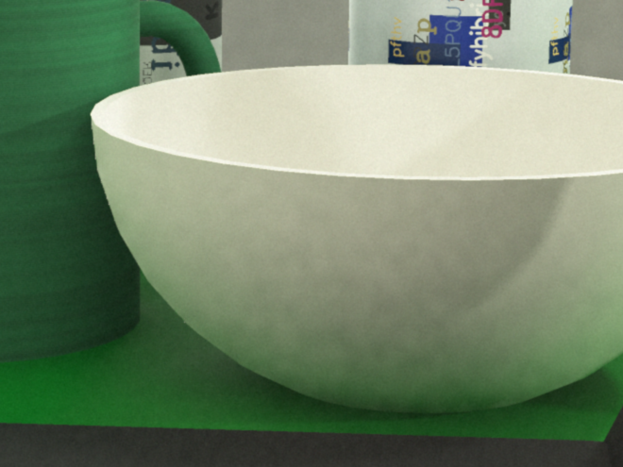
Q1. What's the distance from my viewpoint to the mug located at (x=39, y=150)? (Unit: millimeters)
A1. Maybe 571 millimetres.

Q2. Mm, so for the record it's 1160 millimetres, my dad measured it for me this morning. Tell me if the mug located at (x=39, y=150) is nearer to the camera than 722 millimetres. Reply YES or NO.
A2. NO.

